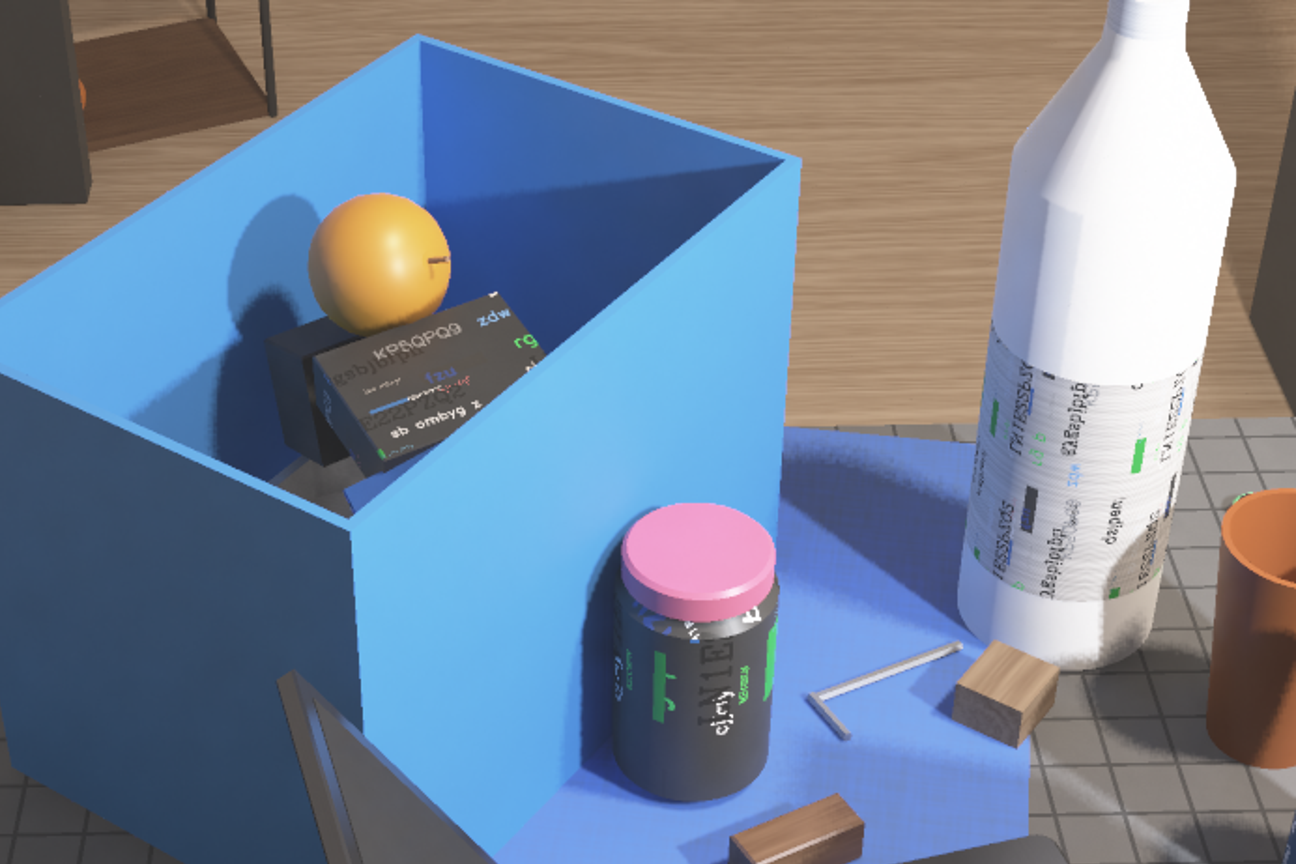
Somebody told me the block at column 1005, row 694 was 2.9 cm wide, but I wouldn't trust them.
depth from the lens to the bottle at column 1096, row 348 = 98.6 cm.
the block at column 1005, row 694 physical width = 3.8 cm.
